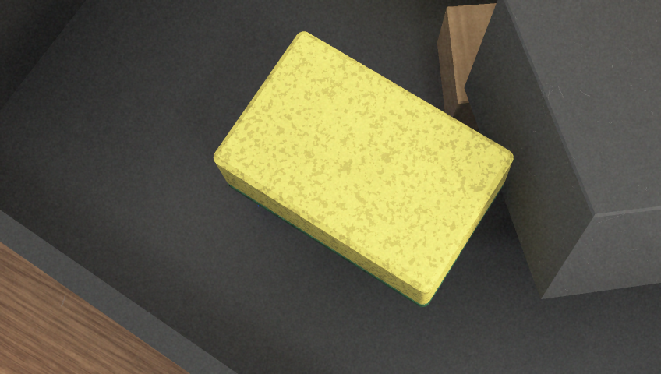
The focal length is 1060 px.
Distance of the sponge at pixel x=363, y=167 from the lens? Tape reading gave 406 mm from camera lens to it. 406 mm.
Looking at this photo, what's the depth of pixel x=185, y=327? 504 mm.
